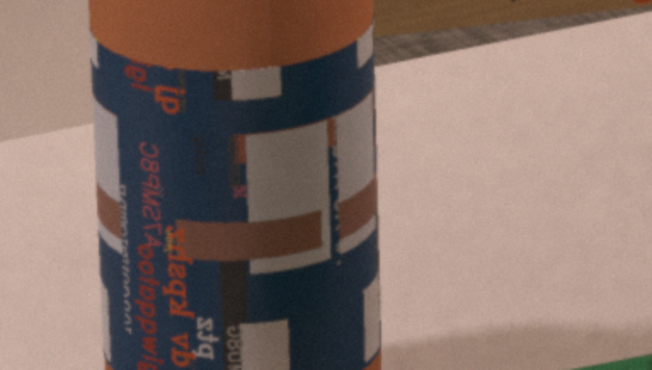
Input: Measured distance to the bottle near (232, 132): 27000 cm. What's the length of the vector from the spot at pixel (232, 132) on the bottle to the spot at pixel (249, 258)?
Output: approx. 2.2 cm
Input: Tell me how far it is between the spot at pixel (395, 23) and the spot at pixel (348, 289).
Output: approx. 270.4 cm
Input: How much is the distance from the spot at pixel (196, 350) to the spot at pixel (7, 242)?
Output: approx. 11 cm
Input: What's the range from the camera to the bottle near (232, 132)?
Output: I think there's been a mix-up: it looks like 90.9 cm, not 27000 cm.
